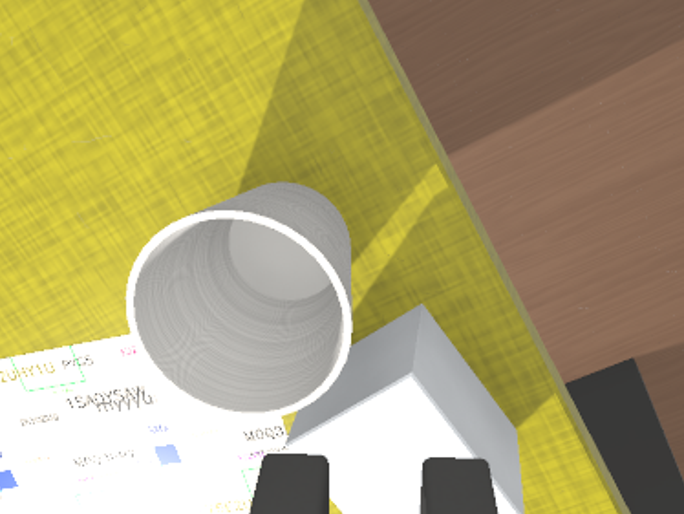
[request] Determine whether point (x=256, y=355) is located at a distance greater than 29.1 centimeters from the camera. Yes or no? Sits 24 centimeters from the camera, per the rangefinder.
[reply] no
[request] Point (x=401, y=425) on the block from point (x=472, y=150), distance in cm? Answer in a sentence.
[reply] A straight line from point (x=401, y=425) on the block to point (x=472, y=150) would be 72.4 centimeters long.
